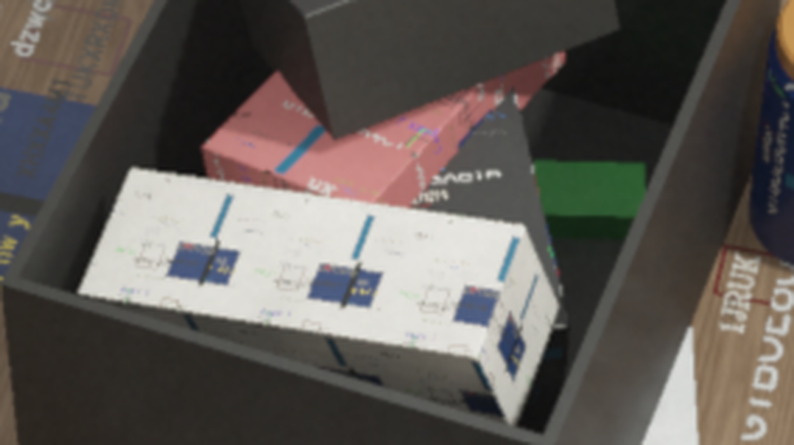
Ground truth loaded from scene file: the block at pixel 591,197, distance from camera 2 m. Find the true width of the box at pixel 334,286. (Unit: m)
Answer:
0.07 m wide.
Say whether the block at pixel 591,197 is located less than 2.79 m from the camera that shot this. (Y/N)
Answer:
Y.
